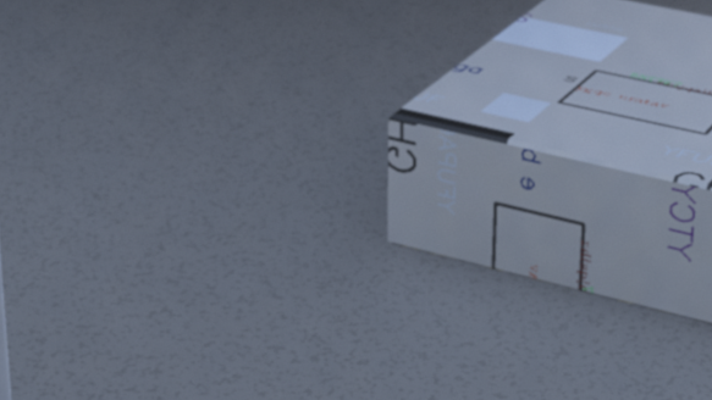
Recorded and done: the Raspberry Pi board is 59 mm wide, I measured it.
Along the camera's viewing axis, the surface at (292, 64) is 531 mm out.
